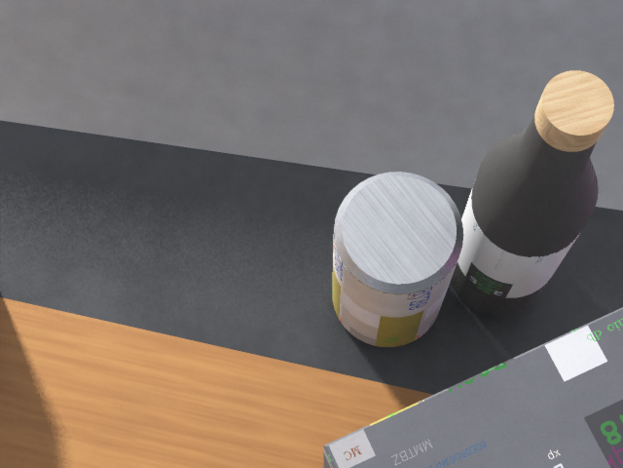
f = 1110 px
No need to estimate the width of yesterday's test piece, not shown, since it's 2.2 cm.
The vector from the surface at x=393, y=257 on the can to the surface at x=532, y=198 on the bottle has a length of 7.8 cm.
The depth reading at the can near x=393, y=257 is 55.8 cm.
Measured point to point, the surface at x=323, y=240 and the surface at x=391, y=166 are 59 cm apart.
